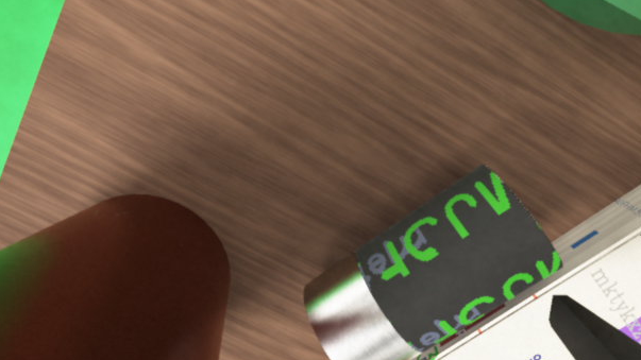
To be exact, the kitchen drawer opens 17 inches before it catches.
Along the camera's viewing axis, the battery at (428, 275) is 4.3 inches out.
